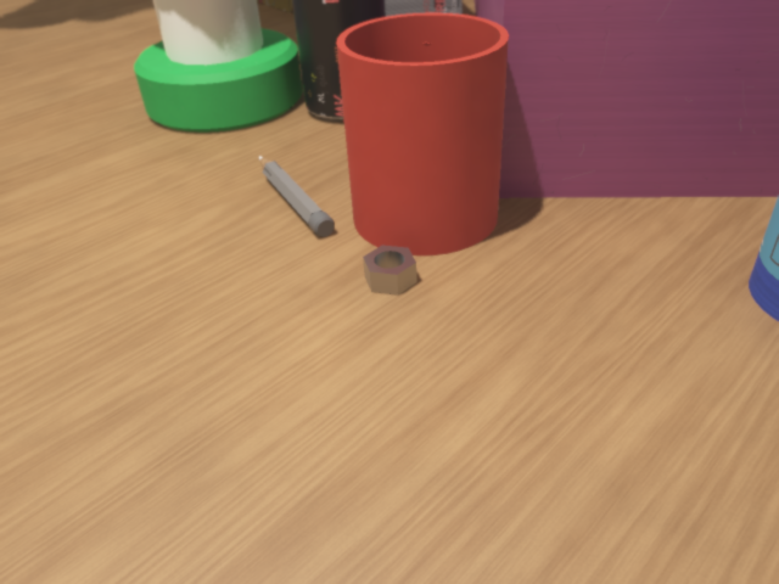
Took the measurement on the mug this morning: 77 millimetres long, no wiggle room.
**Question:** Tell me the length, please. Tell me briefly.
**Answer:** According to the information above, 77 millimetres.

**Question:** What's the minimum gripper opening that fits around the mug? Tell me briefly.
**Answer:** 47 millimetres

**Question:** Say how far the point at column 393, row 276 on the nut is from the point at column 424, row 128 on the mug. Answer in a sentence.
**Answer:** I get 42 millimetres.

